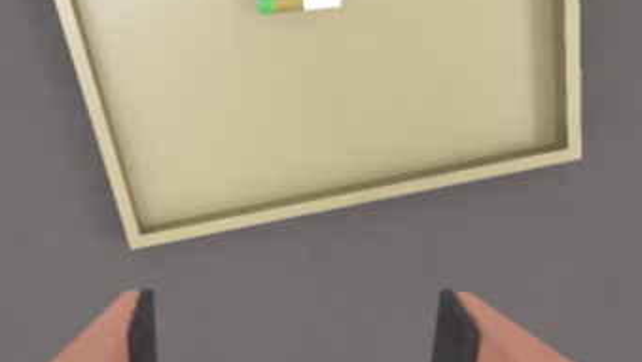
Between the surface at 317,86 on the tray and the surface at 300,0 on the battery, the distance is 50 mm.
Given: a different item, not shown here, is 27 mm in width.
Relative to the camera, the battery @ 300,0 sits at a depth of 340 mm.
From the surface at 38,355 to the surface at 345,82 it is 272 mm.
